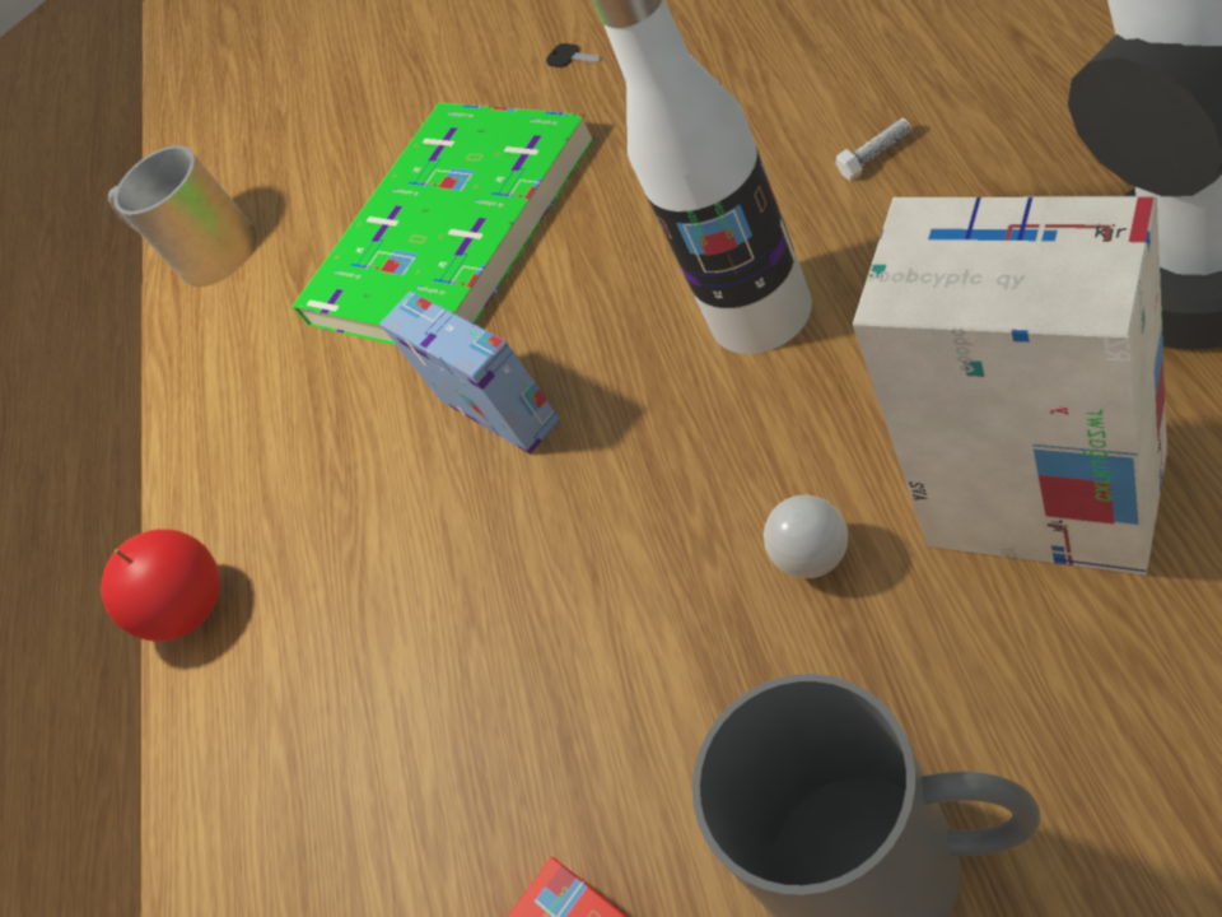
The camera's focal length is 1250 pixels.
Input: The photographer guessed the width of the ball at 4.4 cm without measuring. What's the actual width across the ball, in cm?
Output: approx. 3.8 cm
